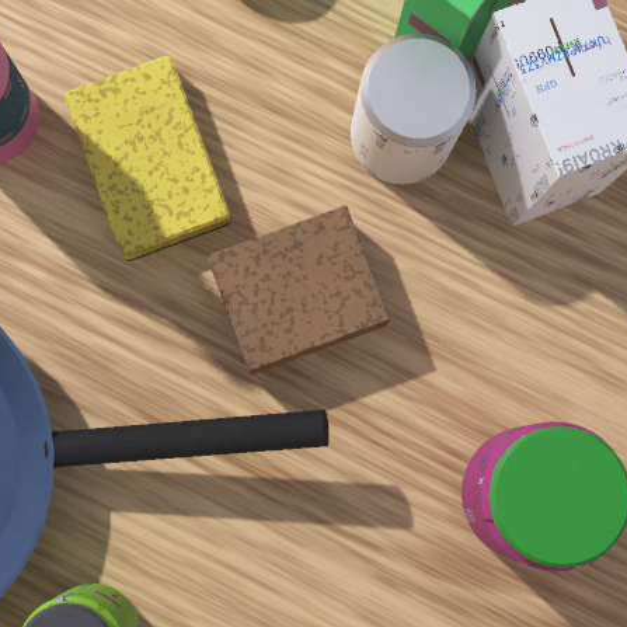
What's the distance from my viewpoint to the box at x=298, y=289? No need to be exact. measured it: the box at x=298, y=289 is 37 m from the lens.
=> About 37 in, going by the photo. Is 37 m a typo?
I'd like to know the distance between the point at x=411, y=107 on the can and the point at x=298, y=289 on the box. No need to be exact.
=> 5 in
